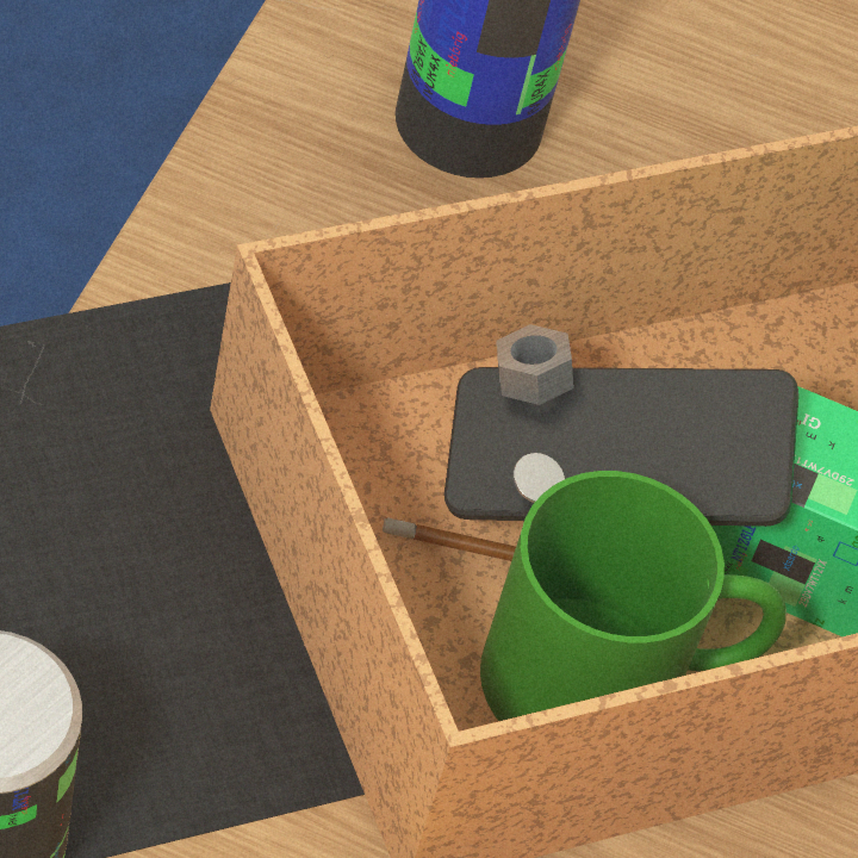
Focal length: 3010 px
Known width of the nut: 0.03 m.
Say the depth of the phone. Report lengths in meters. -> 1.25
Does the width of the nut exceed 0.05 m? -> no
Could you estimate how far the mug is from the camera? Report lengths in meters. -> 1.26
